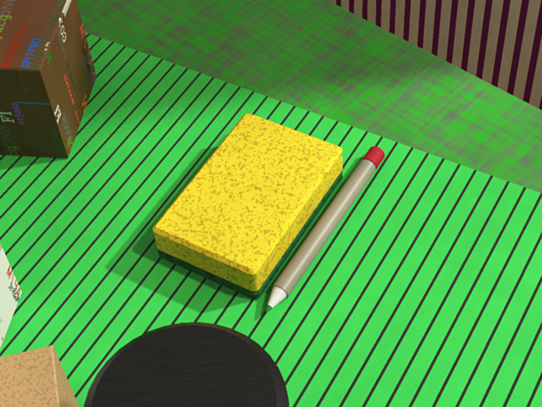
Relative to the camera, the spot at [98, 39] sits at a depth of 65.2 cm.
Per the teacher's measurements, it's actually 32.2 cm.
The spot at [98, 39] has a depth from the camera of 32.2 cm.
